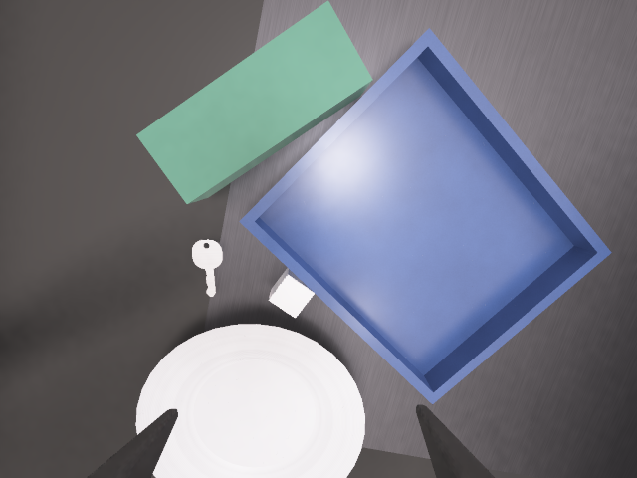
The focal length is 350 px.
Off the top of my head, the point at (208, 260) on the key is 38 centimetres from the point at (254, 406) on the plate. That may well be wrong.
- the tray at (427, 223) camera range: 23 centimetres
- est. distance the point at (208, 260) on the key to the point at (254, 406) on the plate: 11 centimetres
